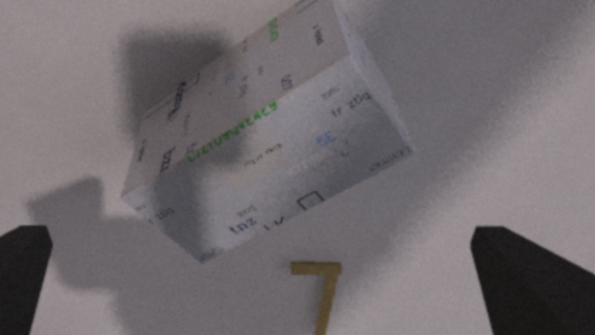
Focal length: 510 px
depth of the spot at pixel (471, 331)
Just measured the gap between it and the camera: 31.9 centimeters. 31.9 centimeters.
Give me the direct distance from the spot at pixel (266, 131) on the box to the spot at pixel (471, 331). About 23.5 centimeters.
